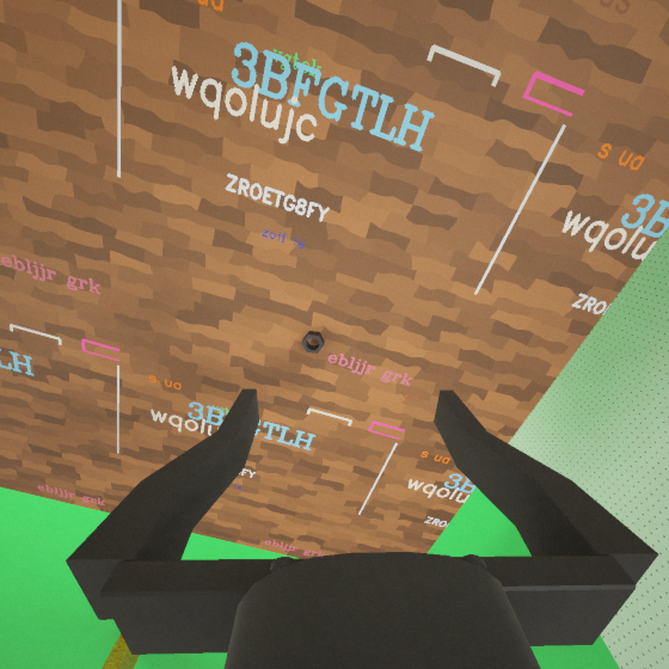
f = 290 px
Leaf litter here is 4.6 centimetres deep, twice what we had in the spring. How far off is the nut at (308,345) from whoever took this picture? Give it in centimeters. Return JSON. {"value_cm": 24.2}
